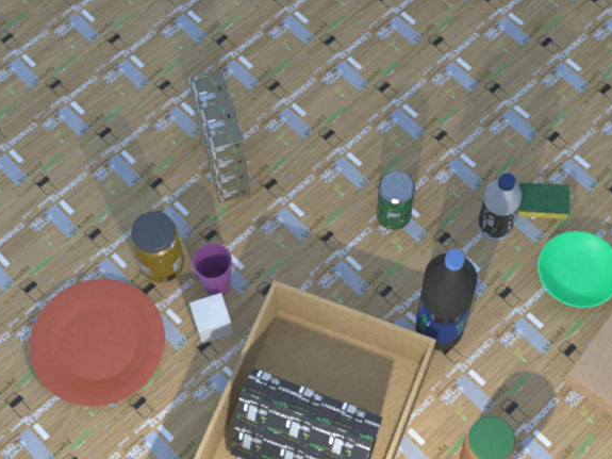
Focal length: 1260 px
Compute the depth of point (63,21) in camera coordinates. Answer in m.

2.58m

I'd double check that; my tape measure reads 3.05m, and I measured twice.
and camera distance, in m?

3.05m

